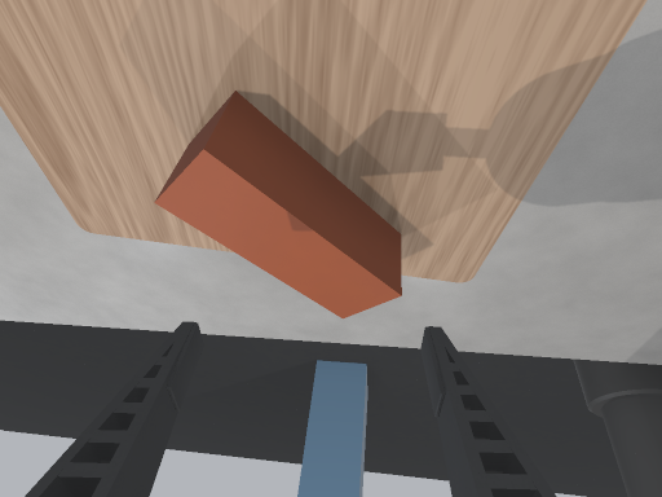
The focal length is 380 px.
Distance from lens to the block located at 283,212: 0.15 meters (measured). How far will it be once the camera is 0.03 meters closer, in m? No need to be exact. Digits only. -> 0.12
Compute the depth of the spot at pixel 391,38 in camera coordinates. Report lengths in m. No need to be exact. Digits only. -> 0.13
